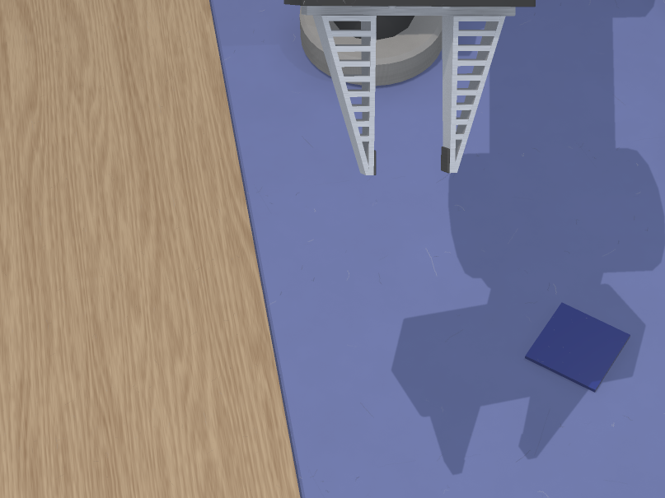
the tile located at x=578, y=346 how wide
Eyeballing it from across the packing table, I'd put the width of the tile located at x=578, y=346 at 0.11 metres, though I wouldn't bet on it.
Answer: 0.06 metres
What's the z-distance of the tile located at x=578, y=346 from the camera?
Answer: 1.33 metres
